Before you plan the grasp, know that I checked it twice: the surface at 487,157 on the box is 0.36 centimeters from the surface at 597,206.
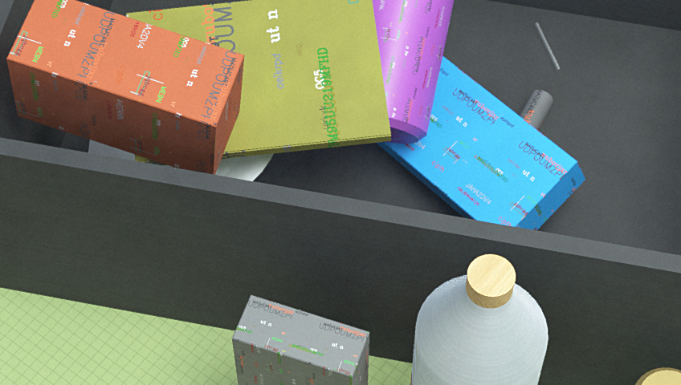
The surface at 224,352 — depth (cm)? Around 128.3 centimeters.
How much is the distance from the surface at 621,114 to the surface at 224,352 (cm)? Somewhere around 42.2 centimeters.
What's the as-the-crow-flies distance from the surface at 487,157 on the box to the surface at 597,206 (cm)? Roughly 12 centimeters. The 0.36 centimeters figure must have the wrong number or unit.
